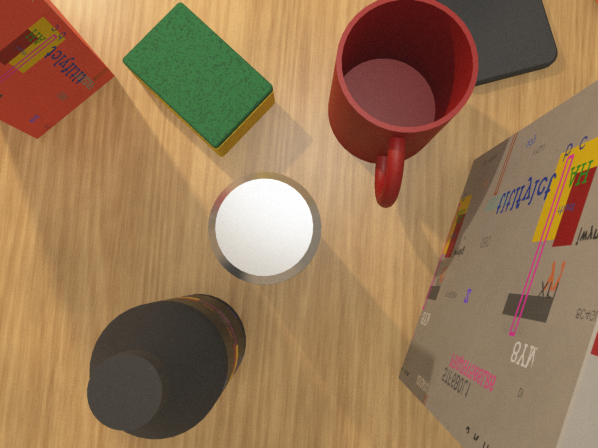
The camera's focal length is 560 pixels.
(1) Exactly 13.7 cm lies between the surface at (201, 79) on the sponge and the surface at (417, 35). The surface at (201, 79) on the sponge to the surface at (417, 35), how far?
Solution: 13.7 cm
